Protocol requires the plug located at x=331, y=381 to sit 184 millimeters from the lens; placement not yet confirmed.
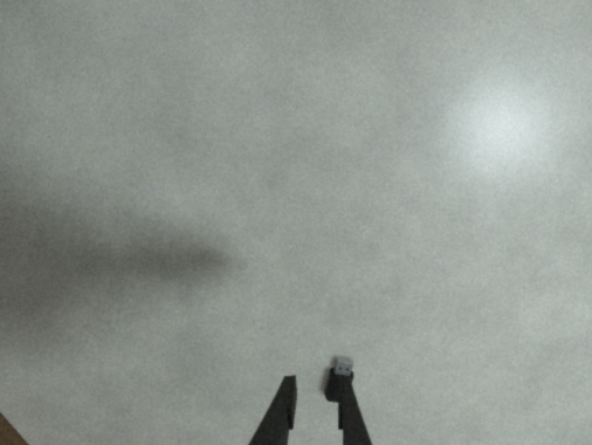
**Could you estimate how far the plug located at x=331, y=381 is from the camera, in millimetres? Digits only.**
271

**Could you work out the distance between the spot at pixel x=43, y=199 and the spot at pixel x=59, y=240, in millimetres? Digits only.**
27

